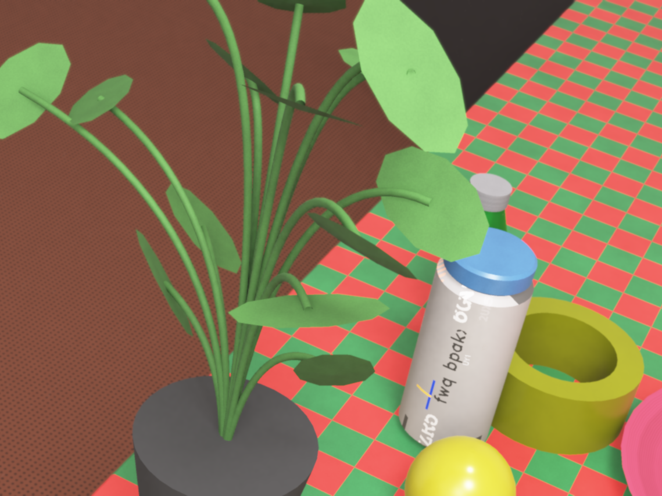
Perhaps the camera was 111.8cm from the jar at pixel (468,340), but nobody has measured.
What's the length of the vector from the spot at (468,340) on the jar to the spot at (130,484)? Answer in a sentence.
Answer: The segment joining the spot at (468,340) on the jar and the spot at (130,484) has a length of 22.4cm.
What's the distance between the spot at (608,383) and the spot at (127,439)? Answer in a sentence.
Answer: In the real scene, the spot at (608,383) and the spot at (127,439) are separated by 114.9cm, point to point.
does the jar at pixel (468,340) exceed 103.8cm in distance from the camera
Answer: no
